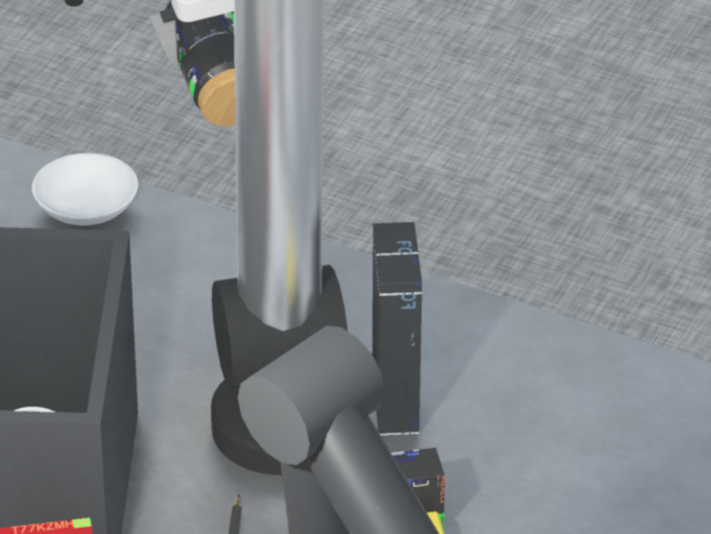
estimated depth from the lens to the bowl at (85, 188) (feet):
11.8
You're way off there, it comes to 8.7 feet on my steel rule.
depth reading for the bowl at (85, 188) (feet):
8.7
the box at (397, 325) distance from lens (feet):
7.8
